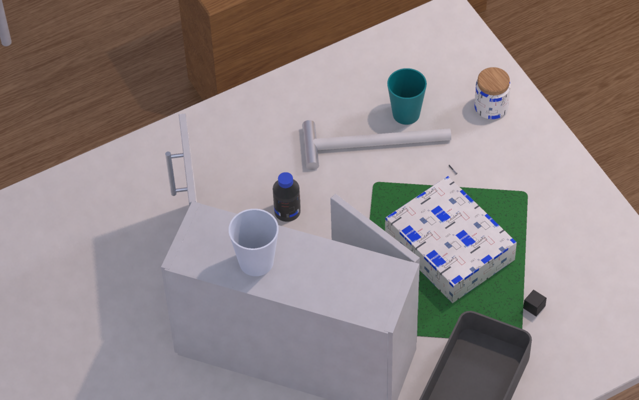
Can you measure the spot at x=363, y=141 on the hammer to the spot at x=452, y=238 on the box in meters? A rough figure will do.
about 0.3m
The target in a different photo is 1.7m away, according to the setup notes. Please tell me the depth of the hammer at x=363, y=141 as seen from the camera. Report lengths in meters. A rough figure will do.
about 4m
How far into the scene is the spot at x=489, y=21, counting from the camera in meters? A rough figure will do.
about 5.4m
